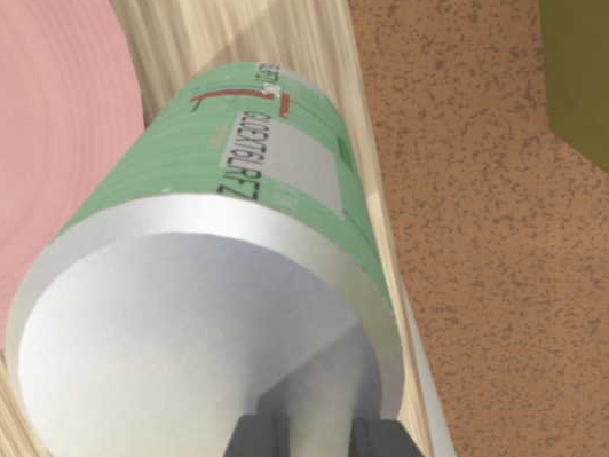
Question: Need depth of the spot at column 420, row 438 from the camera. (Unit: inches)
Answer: 10.2 inches or so.

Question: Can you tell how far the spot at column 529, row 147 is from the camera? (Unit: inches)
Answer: It's about 46.7 inches away.

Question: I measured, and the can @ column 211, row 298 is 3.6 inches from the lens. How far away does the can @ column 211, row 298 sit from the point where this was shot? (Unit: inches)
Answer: It's 3.6 inches.

